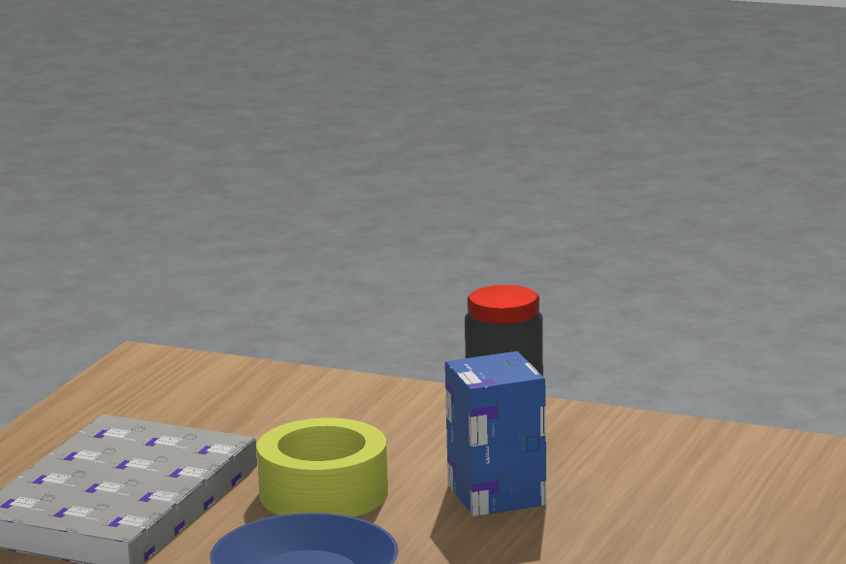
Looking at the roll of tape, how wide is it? 0.11 meters
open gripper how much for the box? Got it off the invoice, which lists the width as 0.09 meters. 0.09 meters
